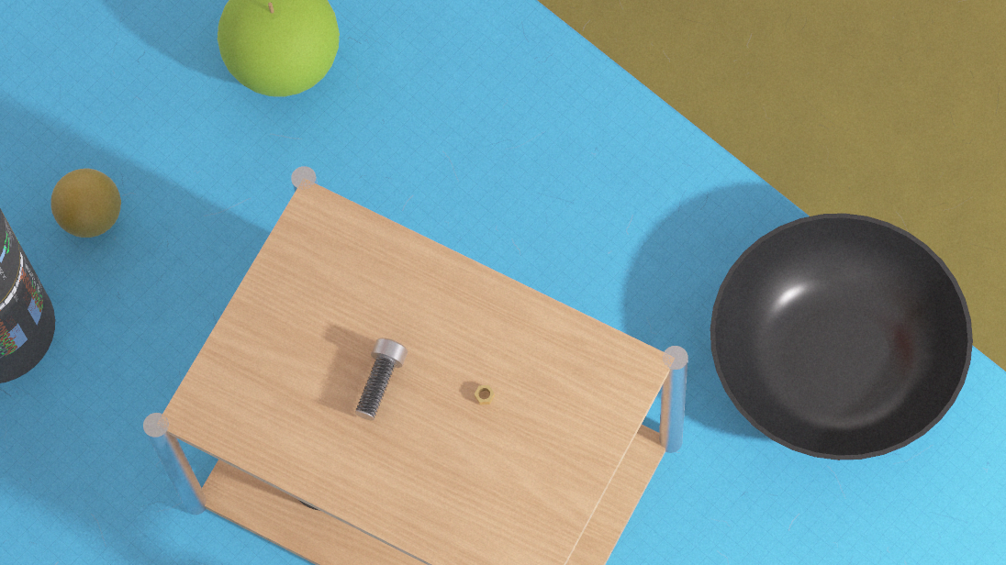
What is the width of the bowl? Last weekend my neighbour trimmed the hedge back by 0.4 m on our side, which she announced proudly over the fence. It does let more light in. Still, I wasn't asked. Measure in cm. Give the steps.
Depth ≈ 169.5 cm
Opposite edges: (712, 320), (971, 353)
Size in pixels = √((971 - 712)² + (353 - 320)²) = 261 px
Focal length ≈ 2840 px
Physical size = depth × size in pixels / focal length = 169.5 × 261 / 2840 = 15.6 cm
